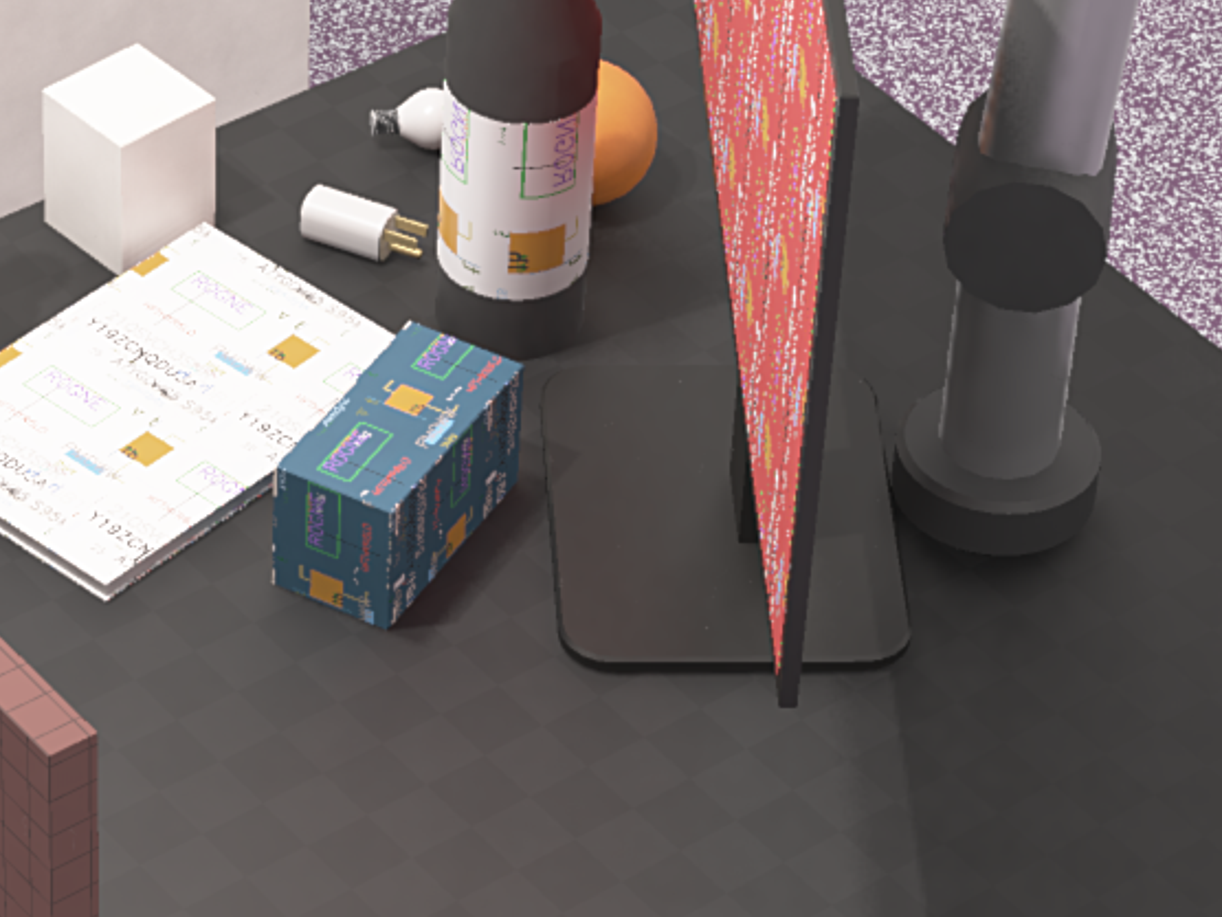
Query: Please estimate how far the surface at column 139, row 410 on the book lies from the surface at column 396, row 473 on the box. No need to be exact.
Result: 18 cm.
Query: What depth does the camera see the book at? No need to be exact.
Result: 267 cm.
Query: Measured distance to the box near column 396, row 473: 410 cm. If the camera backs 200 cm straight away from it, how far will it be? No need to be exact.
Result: 610 cm.
